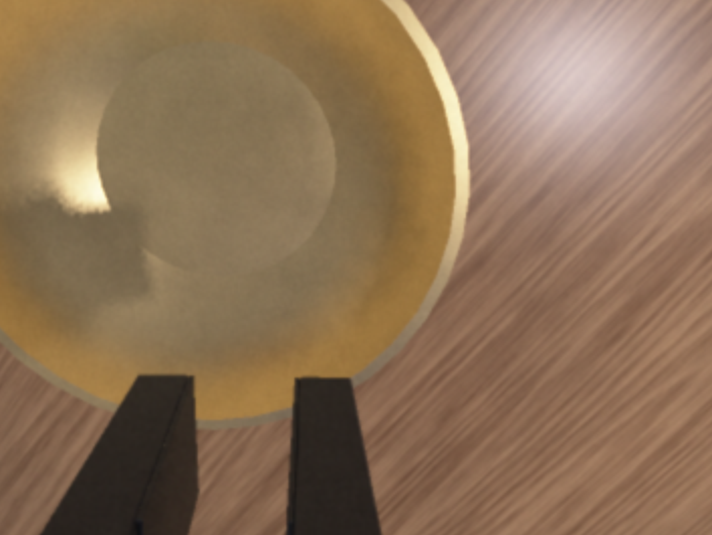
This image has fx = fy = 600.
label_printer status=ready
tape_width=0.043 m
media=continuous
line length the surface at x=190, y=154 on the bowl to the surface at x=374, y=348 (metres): 0.073
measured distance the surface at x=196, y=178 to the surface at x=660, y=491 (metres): 0.193
